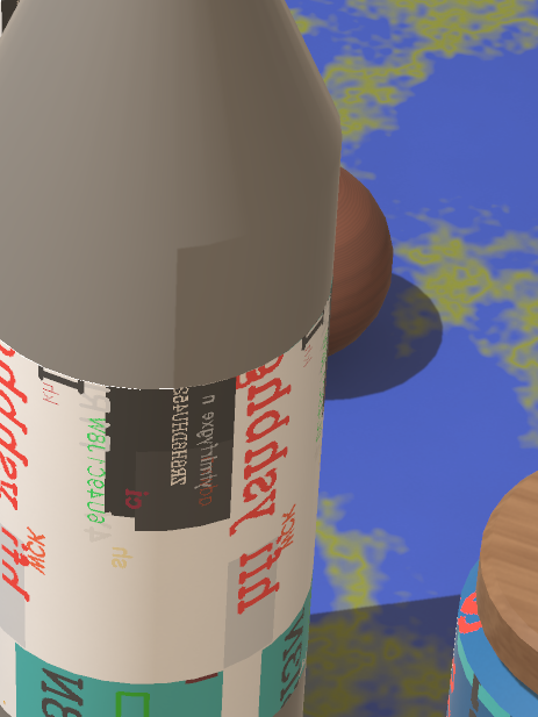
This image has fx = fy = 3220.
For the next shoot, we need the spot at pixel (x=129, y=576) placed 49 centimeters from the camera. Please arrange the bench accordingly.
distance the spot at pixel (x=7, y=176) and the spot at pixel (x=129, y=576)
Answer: Looks like 9.8 centimeters.
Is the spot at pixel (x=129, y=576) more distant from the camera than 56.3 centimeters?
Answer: yes
